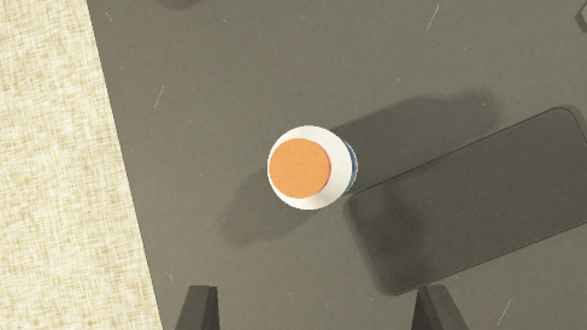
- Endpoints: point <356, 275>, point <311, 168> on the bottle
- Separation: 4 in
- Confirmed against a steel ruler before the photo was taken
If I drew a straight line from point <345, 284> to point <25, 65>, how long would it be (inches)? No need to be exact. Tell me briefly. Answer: Straight line: 40 in.
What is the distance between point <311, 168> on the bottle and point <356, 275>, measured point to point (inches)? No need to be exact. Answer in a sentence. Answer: That's given as 4 in.
